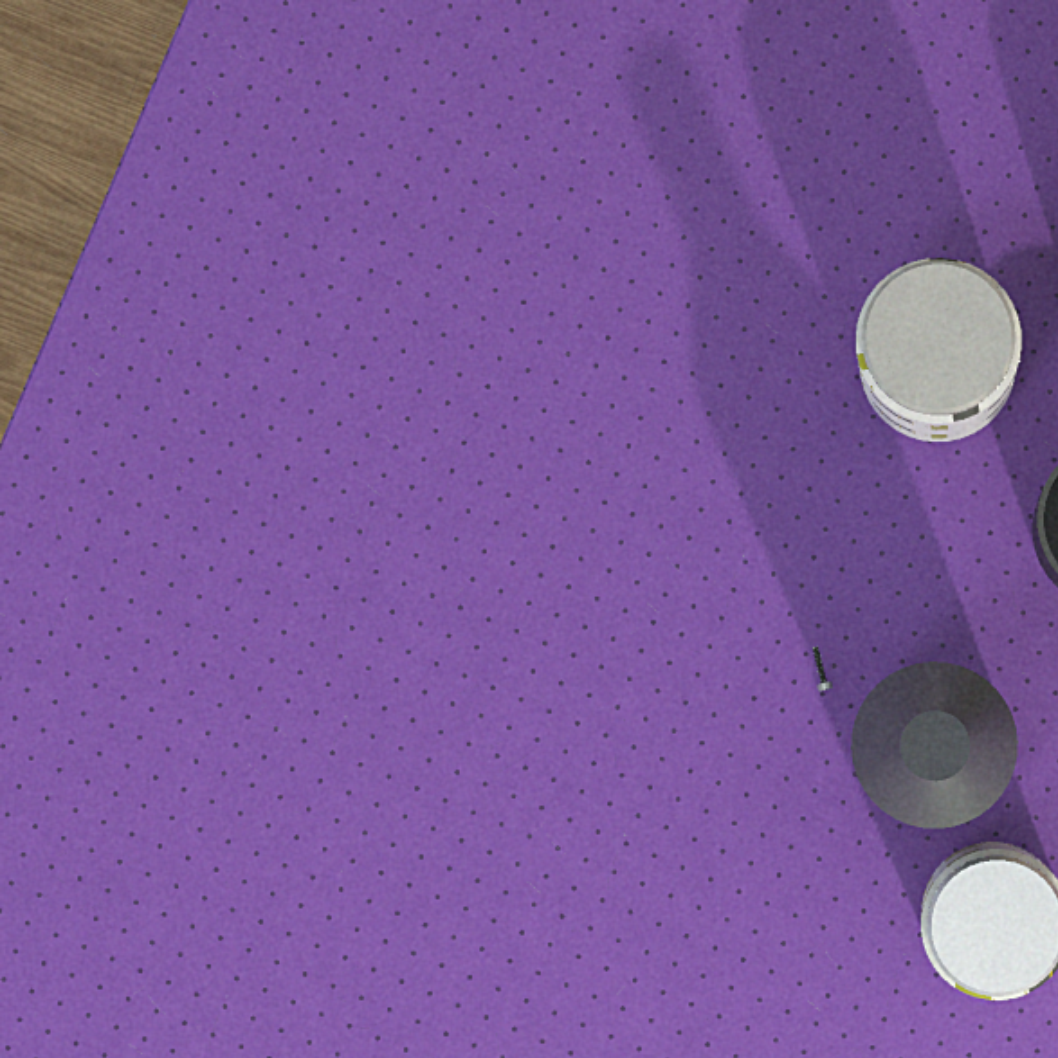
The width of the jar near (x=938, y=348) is 0.08 metres.
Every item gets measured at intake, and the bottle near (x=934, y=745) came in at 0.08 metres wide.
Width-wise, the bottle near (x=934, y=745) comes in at 0.08 metres.
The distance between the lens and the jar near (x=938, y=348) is 2.08 metres.
